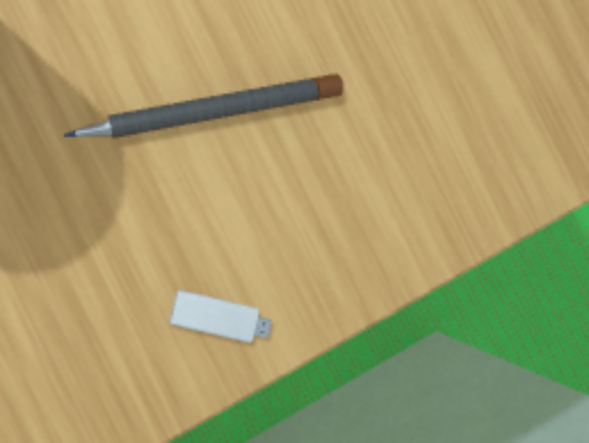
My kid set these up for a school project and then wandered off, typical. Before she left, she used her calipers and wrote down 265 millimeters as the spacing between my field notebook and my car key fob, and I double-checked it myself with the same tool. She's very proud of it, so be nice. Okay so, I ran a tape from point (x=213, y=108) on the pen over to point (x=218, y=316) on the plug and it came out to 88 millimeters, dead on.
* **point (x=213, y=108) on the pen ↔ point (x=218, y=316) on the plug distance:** 88 millimeters
